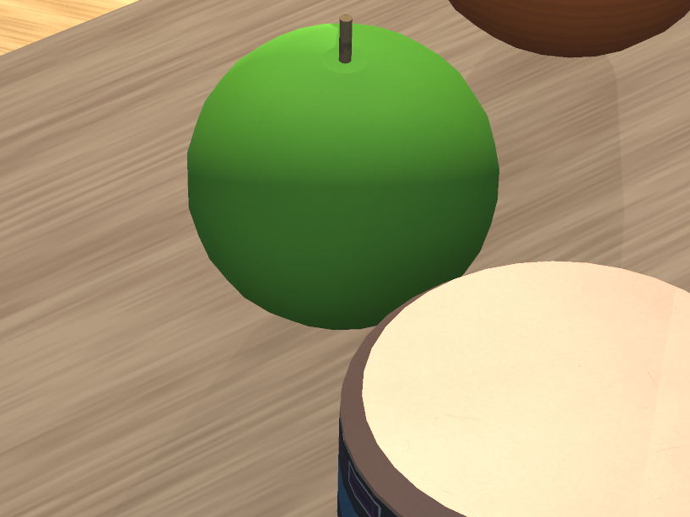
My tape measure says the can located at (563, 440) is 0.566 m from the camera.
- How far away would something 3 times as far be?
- 1.698 m.
